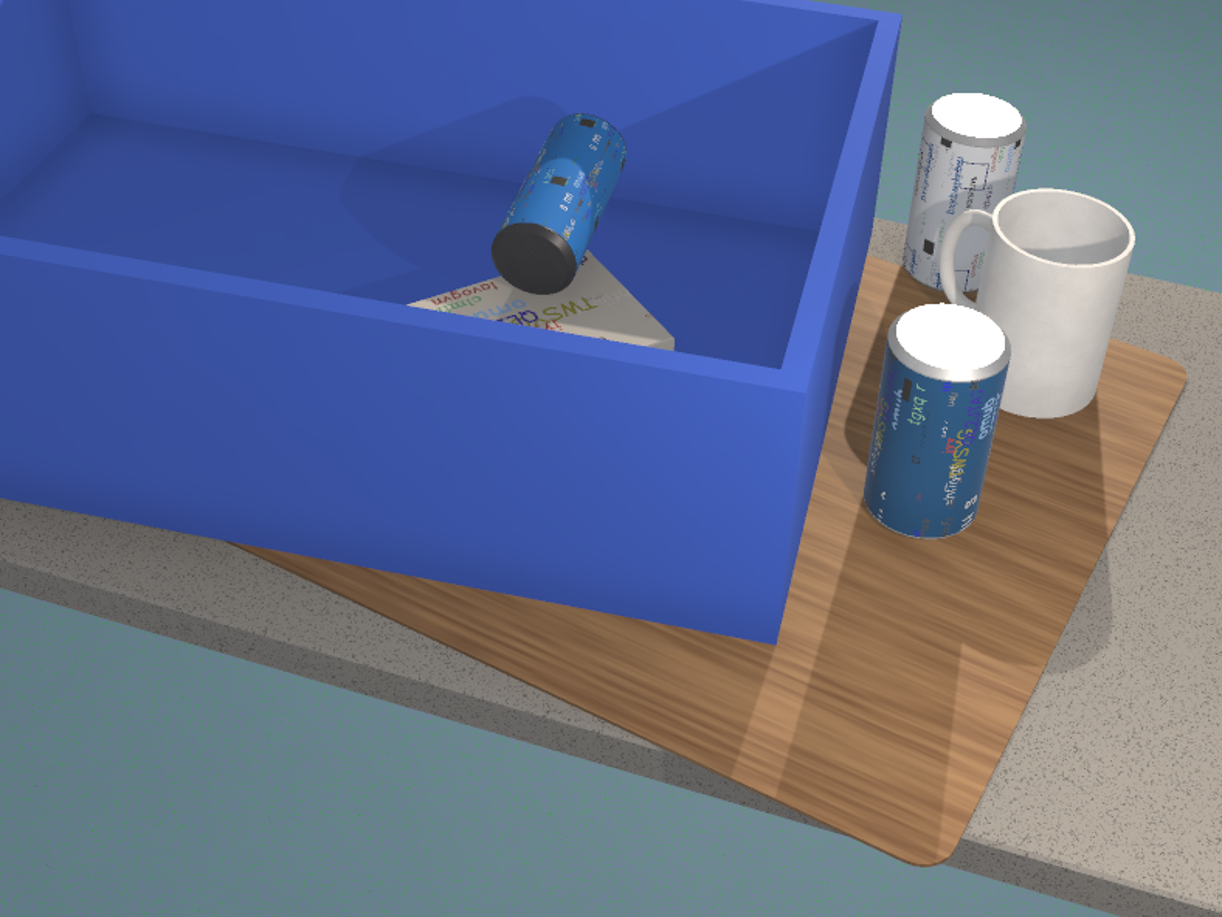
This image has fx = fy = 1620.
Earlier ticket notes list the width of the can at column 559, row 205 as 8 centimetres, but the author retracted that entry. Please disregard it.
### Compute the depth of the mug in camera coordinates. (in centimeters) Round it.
95

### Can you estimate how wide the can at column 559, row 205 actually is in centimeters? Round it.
5

